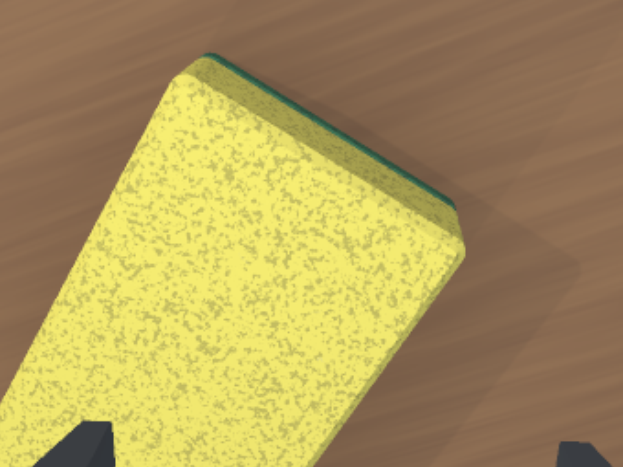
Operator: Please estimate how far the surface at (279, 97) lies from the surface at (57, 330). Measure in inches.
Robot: approx 2.7 inches
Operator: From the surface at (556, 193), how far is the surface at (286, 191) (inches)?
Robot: Close to 2.6 inches.
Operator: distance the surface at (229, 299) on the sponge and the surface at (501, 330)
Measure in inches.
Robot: Looks like 2.8 inches.
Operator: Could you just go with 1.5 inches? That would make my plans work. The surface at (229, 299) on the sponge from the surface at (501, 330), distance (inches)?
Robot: ~2.8 inches
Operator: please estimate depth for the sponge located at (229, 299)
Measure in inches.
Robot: It's roughly 7.4 inches from the lens.
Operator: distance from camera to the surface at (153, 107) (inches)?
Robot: 8.2 inches.
